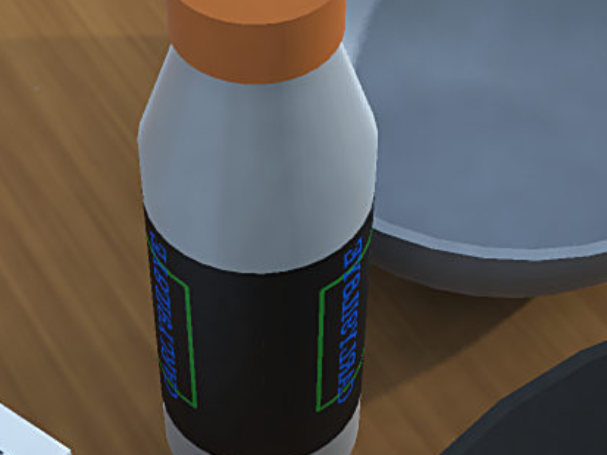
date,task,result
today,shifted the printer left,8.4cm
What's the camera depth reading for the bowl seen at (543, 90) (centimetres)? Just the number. 41.4
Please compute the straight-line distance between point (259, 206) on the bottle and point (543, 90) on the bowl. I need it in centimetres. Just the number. 16.9
